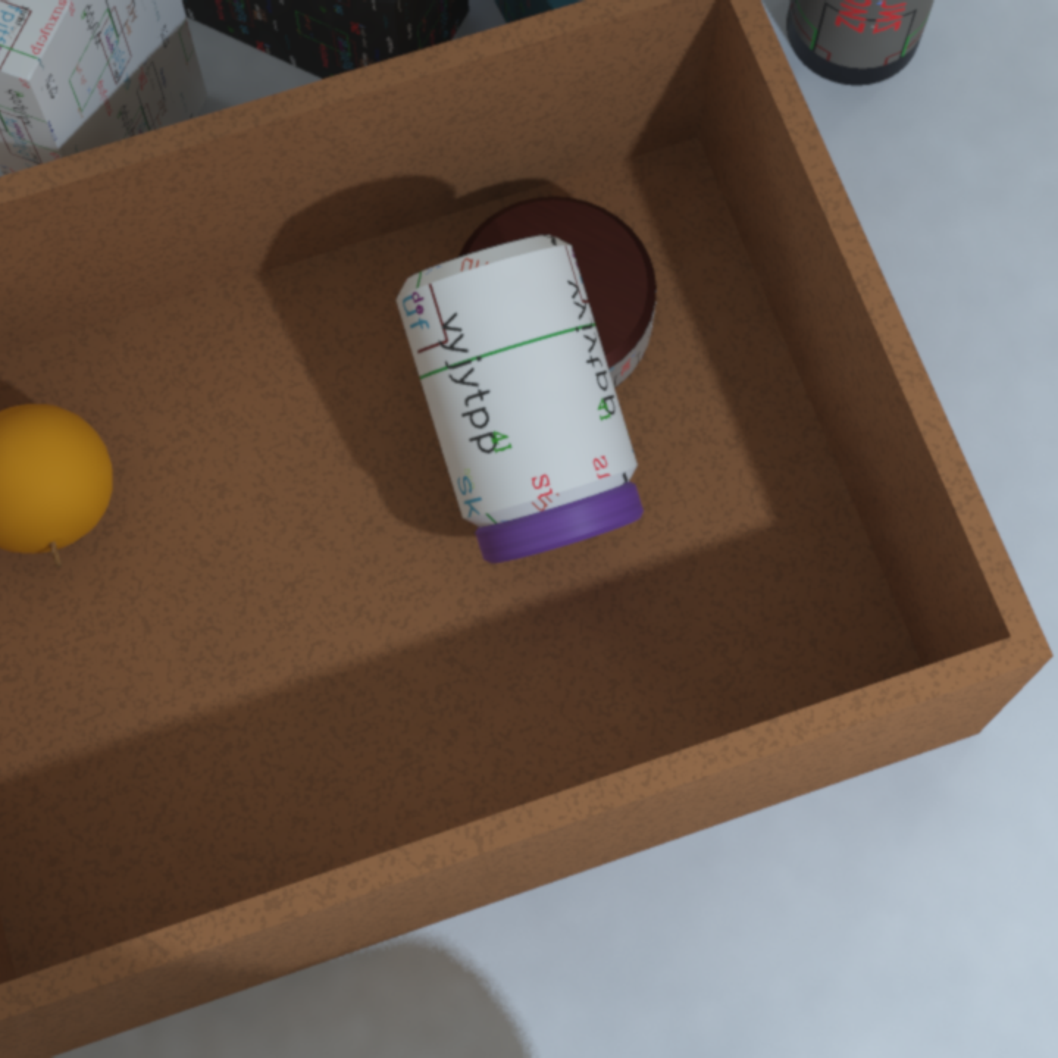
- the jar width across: 6.9 cm.
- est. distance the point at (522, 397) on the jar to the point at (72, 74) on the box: 20.7 cm.
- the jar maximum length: 11.3 cm.
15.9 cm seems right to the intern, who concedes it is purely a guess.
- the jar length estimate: 11.3 cm.
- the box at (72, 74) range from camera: 75.6 cm.
